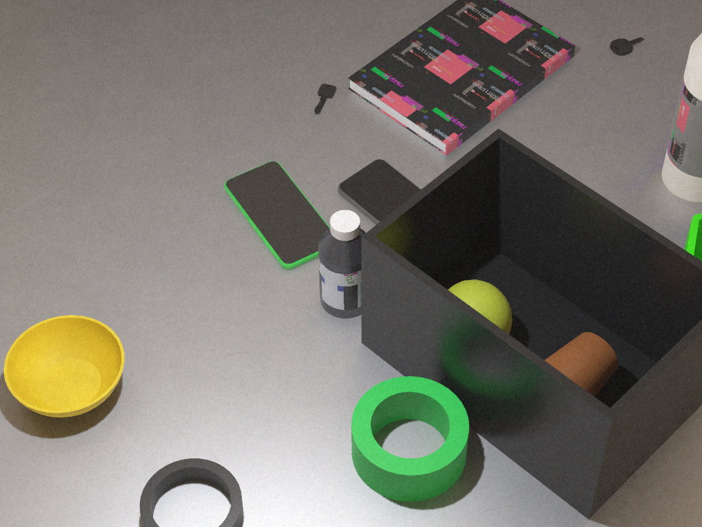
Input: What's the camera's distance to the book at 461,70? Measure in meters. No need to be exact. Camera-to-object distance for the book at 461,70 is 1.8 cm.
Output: Roughly 1.8 m. The 1.8 cm figure must have the wrong number or unit.
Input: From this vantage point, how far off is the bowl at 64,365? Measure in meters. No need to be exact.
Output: Around 1.5 m.
